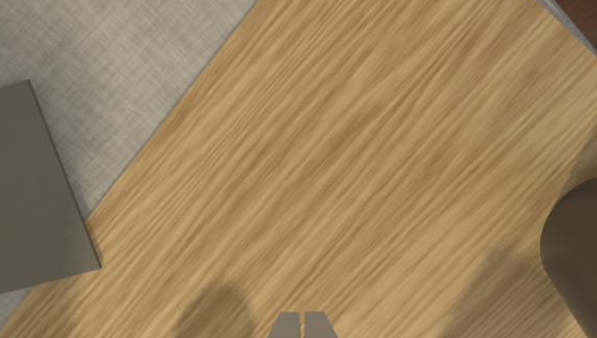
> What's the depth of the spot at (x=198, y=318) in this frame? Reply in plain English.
I'd estimate 0.223 m.
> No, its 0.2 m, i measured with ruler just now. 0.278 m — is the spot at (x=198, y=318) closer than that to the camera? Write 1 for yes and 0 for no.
1
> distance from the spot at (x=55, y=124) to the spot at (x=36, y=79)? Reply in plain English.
0.016 m
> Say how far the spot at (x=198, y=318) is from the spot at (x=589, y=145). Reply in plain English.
Straight line: 0.151 m.
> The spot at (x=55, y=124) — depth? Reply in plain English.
The depth is 0.183 m.
